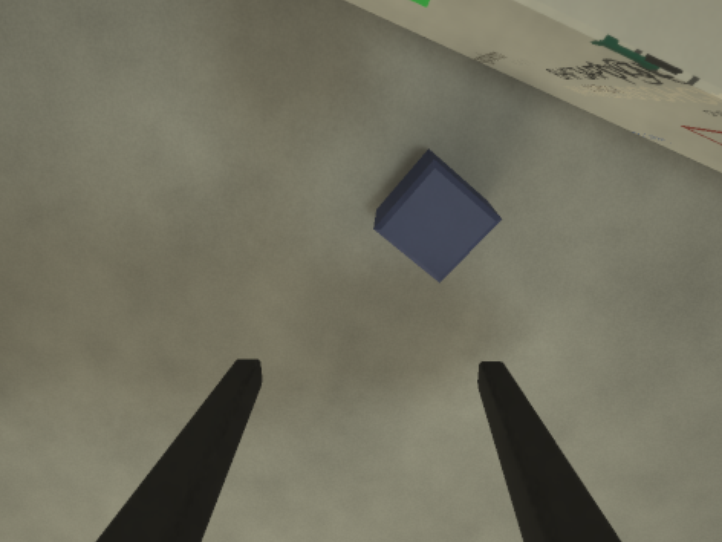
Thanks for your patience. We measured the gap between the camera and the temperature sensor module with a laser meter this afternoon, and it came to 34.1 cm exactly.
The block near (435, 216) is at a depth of 12.1 cm.
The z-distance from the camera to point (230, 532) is 20.1 cm.
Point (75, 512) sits 20.2 cm from the camera.
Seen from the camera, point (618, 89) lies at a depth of 8 cm.
